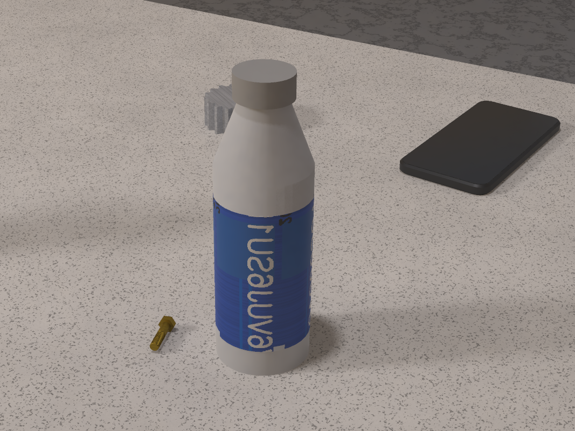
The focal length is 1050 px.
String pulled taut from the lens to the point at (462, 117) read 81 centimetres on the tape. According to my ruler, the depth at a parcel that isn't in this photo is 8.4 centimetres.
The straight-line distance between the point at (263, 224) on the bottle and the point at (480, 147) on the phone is 31.4 centimetres.
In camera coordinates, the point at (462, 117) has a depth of 81 centimetres.
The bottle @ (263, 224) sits 49.4 centimetres from the camera.
